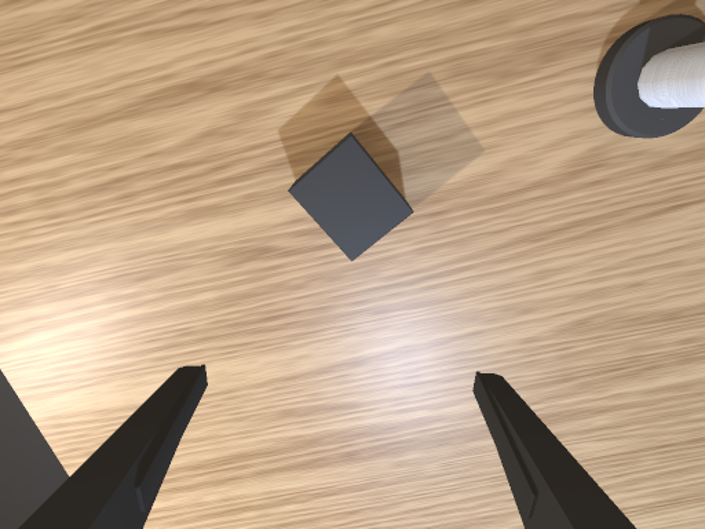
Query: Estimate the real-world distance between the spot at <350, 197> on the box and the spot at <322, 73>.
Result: approx. 10.8 cm
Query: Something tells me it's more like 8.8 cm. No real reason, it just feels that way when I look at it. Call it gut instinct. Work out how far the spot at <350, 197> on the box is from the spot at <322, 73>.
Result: approx. 10.8 cm
